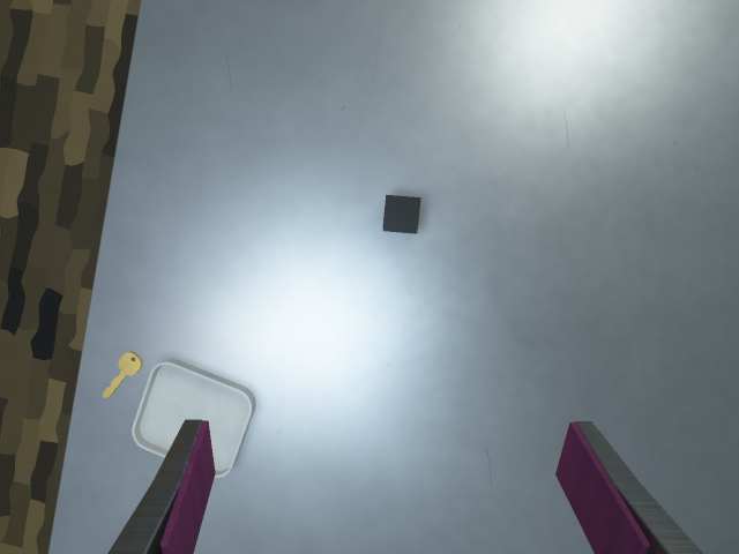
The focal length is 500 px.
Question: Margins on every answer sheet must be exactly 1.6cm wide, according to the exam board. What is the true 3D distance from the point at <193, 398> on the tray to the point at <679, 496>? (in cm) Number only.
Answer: 40.7

